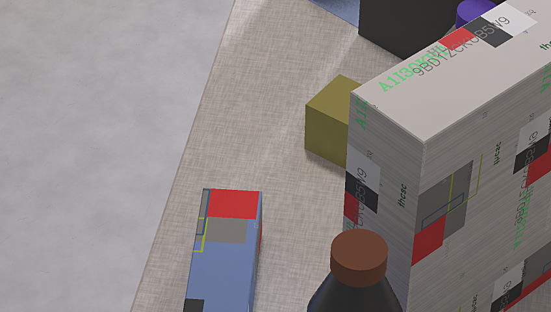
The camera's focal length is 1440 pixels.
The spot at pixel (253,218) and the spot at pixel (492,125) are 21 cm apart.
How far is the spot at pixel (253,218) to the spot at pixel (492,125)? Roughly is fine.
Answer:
21 cm
